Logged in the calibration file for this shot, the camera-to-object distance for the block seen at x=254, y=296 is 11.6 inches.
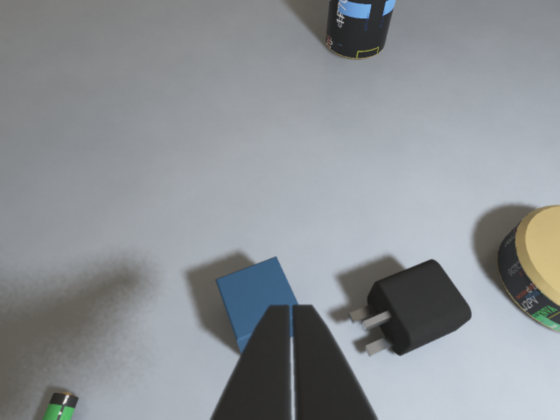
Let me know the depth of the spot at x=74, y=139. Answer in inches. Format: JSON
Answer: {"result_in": 18.2}
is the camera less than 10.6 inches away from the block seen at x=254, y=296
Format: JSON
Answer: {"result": false}
